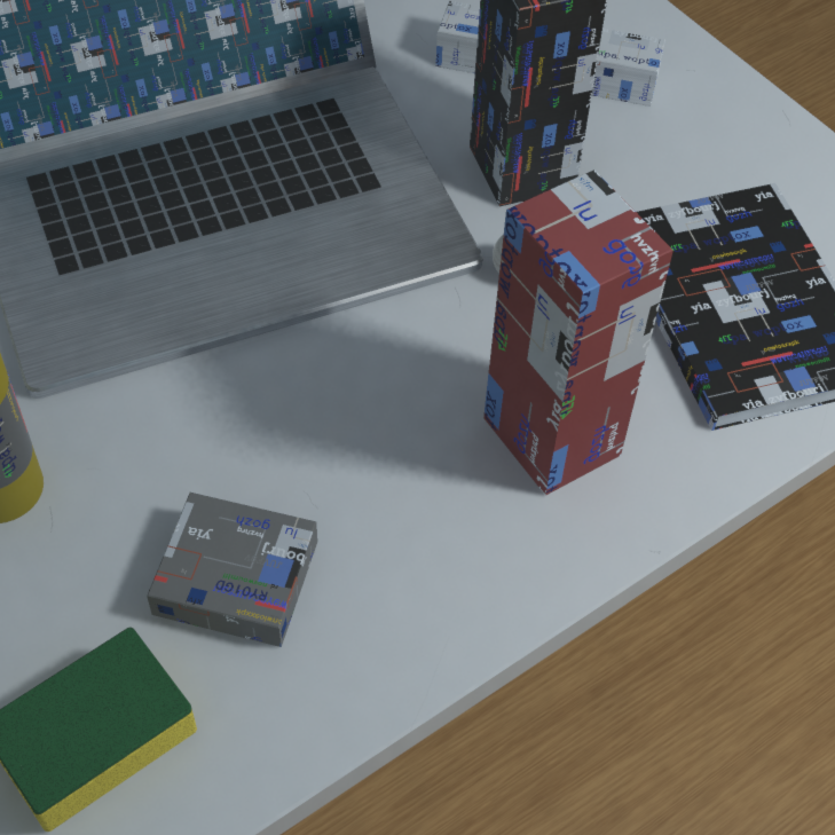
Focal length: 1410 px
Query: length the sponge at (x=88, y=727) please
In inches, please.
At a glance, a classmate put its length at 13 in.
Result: I make the sponge at (x=88, y=727) about 4.2 in.
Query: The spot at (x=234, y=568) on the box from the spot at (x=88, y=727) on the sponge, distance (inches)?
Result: Just about 5.5 in.
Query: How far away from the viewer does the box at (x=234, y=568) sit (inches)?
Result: Close to 36 in.
